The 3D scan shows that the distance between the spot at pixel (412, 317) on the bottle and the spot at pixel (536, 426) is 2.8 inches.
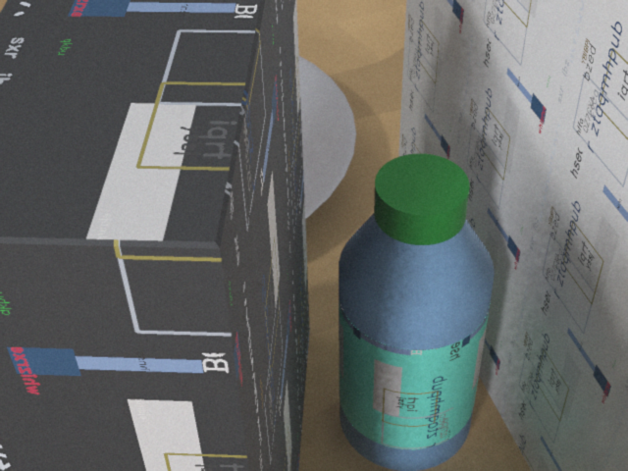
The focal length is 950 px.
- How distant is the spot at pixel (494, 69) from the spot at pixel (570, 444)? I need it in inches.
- 4.6 inches
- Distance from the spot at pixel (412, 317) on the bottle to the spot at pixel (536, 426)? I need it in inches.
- 2.8 inches
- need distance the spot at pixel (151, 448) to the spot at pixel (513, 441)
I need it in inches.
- 7.4 inches
